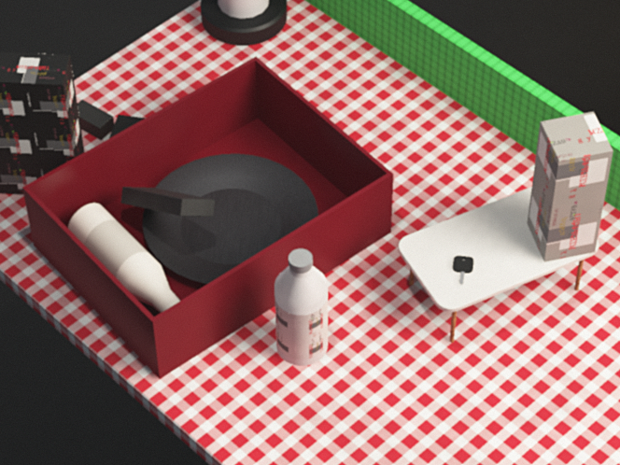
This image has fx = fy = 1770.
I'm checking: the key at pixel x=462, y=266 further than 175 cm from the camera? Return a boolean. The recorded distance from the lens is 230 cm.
true
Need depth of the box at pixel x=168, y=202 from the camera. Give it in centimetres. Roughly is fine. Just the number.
235
